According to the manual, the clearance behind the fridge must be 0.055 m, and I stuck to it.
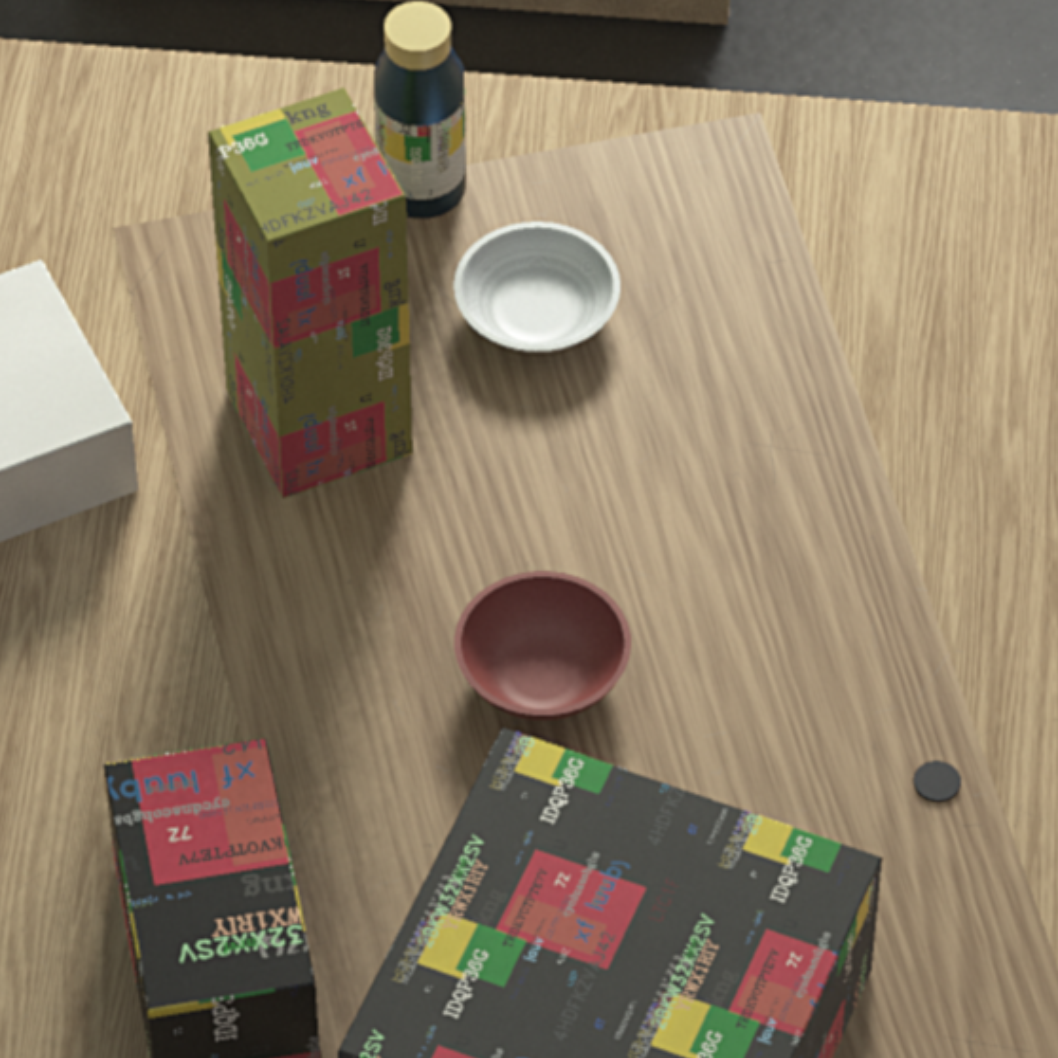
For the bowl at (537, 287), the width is 0.08 m.
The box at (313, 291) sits 2.35 m from the camera.
